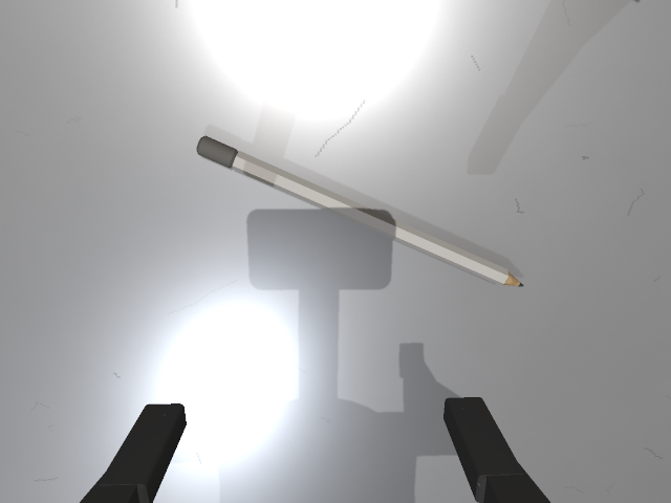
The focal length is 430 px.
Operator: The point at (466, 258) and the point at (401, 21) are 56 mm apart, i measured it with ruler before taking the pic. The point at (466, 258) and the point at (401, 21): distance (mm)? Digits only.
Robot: 56
